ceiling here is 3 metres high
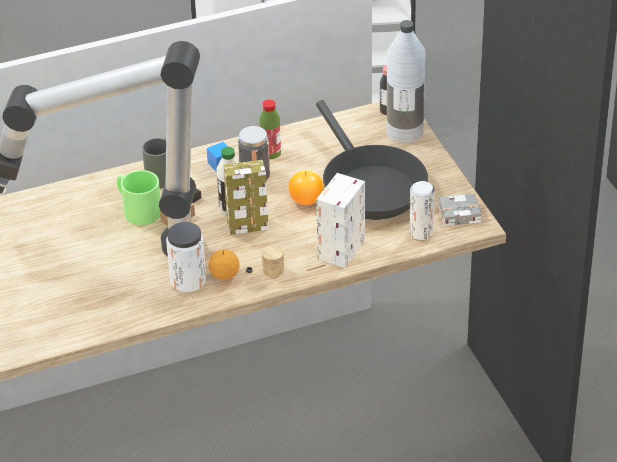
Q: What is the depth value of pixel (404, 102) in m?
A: 4.33 metres
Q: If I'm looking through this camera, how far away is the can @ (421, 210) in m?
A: 4.08 metres
